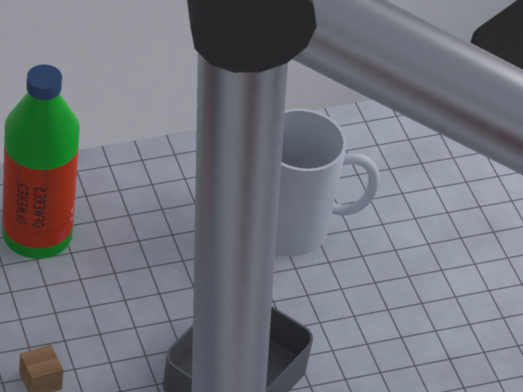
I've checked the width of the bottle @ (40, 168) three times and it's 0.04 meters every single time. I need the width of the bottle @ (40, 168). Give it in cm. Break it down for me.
Physical span ~ 4.0 cm, as given
There's nothing to calculate: the width is 4.0 cm.
